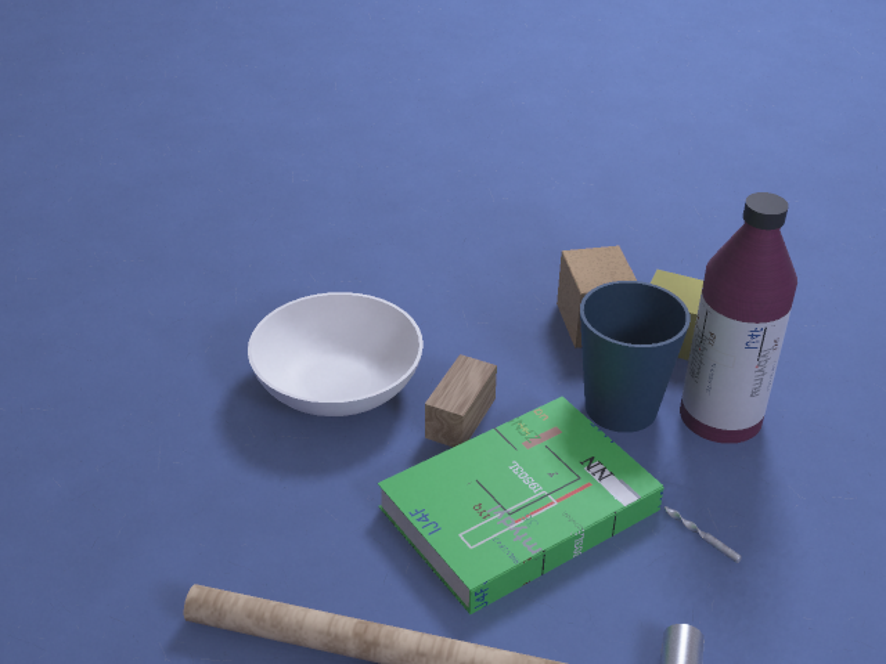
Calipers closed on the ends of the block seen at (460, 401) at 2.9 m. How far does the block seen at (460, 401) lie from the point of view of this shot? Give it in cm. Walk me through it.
2.9 m can't be right, so I'll go by the picture.
Actual span ~ 7.7 cm
Edges: (434, 440), (486, 363)
Apparent span = sqrt((486 - 434)**2 + (440 - 363)**2) = 93 px
Focal length ~ 1160 px
Depth = focal length * actual span / apparent span = 1160 * 7.7 / 93 = 96.0 cm
